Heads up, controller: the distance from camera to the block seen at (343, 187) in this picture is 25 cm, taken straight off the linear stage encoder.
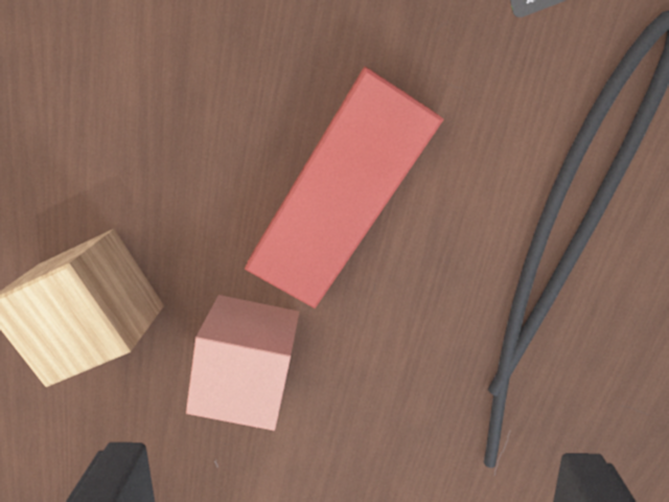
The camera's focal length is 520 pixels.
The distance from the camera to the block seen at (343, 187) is 25 cm.
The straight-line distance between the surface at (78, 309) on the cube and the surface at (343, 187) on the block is 13.8 cm.
